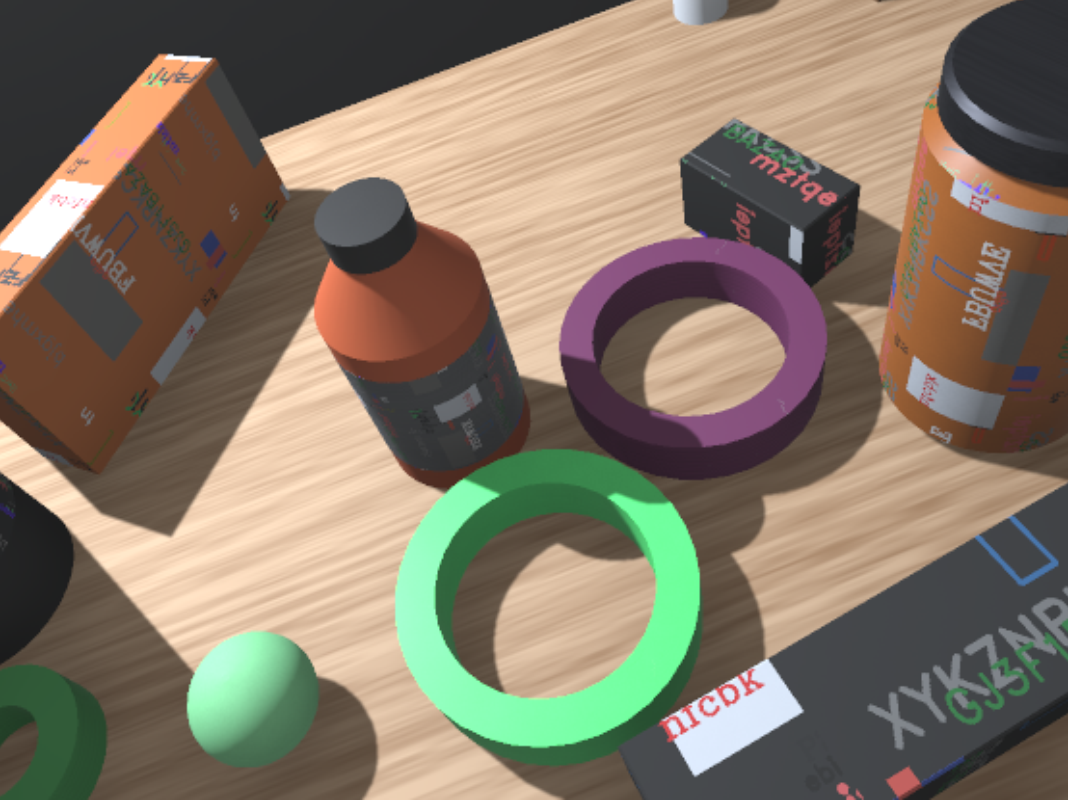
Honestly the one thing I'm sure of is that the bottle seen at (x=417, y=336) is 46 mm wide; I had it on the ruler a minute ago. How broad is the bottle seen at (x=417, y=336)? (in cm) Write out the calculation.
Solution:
Actual size = 4.6 cm (your figure)
So the width is 4.6 cm.
